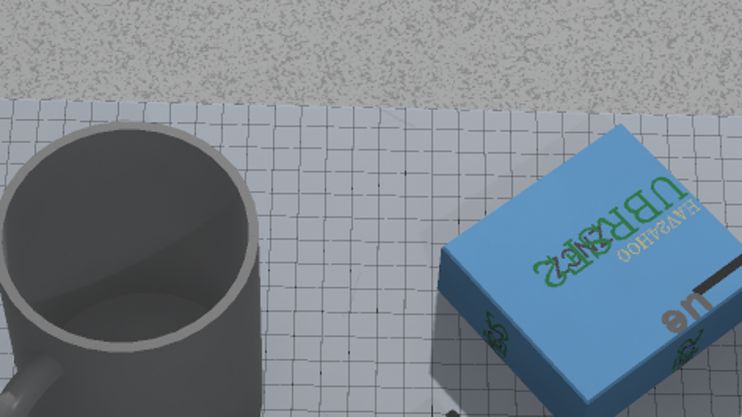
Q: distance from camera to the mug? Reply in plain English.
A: Around 809 mm.
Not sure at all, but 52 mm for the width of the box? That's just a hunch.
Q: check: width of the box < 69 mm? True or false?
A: False
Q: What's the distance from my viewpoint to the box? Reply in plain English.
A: Around 798 mm.
